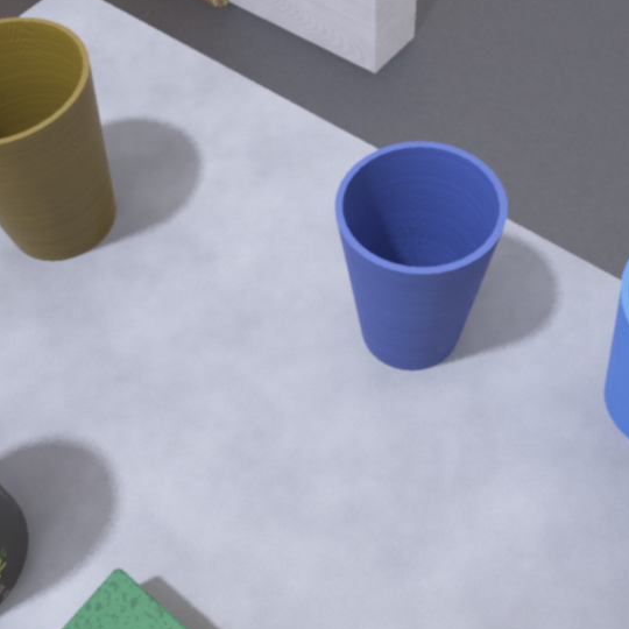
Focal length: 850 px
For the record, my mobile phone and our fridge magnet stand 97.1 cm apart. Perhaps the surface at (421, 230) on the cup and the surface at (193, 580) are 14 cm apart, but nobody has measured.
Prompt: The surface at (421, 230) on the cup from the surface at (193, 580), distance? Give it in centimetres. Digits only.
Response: 18.6

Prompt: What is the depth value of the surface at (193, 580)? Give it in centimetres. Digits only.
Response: 36.4

